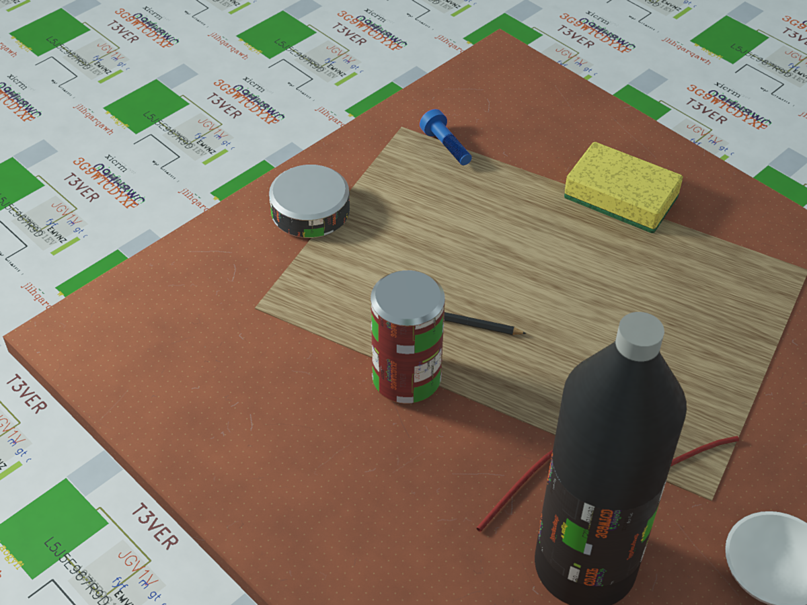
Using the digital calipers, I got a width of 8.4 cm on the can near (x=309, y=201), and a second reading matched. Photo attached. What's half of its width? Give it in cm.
That comes to 4.2 centimetres.
